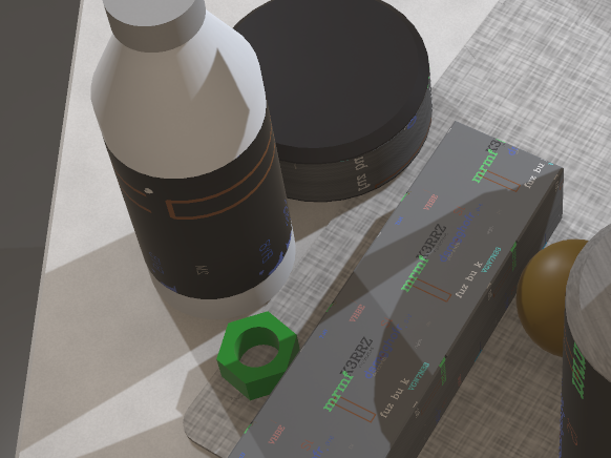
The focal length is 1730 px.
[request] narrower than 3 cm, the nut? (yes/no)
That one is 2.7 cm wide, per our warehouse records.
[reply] Yes.
